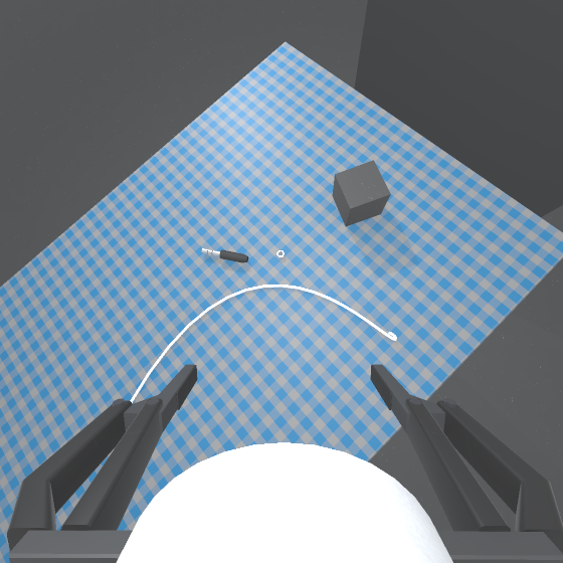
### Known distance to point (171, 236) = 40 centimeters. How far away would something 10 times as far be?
That would be 400 centimeters.

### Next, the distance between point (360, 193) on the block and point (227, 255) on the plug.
The direct distance between point (360, 193) on the block and point (227, 255) on the plug works out to 19 centimeters.

